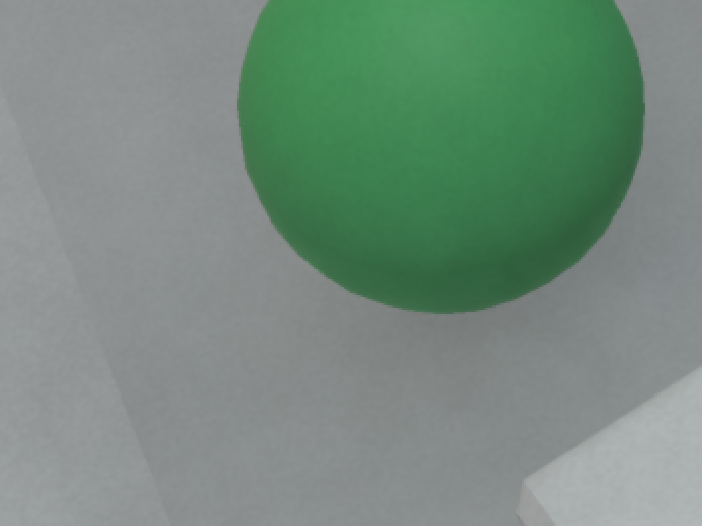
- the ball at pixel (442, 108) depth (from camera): 50cm
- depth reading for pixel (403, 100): 50cm
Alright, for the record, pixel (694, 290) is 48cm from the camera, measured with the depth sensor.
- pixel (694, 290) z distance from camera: 48cm
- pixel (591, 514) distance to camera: 45cm
